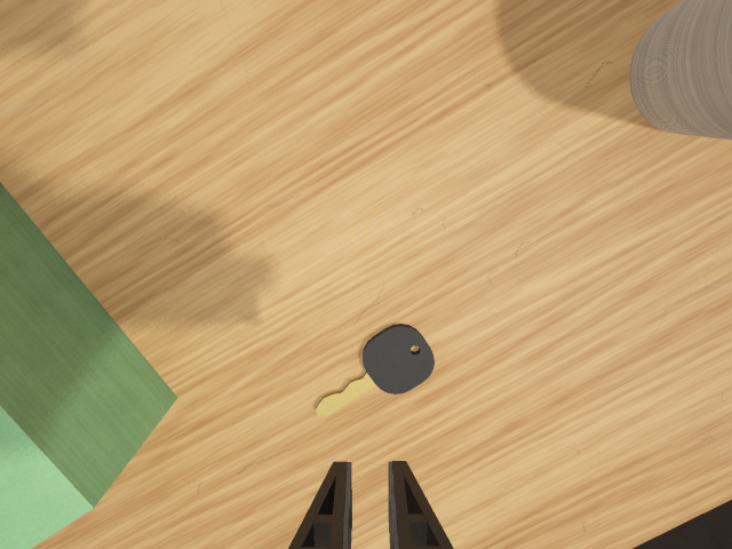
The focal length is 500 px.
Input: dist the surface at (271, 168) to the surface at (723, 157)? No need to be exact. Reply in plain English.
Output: My estimate is 17cm.
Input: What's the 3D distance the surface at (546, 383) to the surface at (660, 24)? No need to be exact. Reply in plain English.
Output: Somewhere around 14cm.
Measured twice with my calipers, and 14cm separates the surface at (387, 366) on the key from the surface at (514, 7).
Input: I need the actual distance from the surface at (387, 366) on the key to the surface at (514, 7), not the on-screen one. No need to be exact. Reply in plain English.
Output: 14cm, as you mentioned.
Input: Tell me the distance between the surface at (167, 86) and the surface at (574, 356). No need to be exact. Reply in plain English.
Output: I get 19cm.
